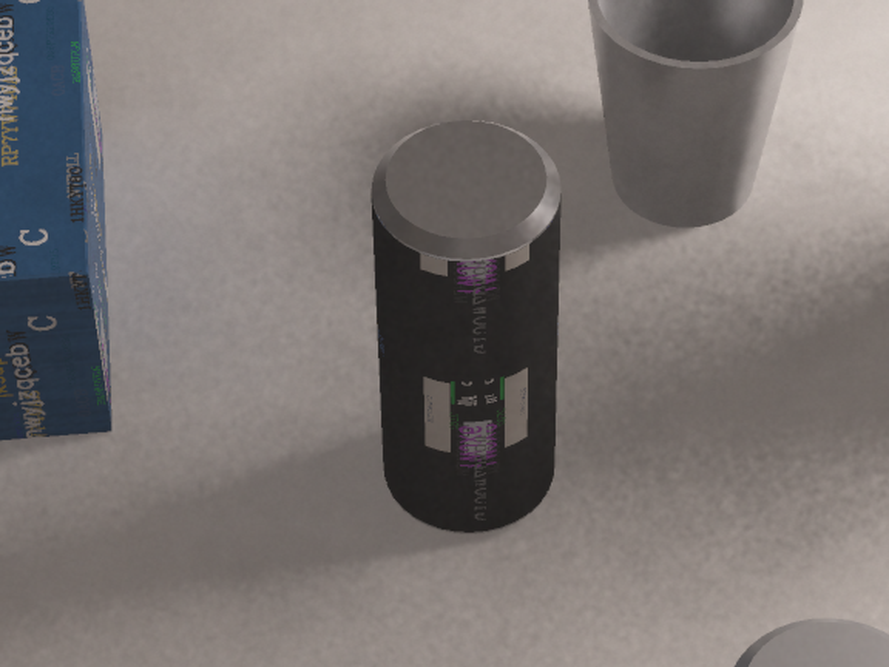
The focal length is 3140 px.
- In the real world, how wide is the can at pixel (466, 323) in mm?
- 52 mm
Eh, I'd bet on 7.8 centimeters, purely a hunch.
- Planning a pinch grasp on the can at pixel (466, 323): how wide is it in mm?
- 52 mm
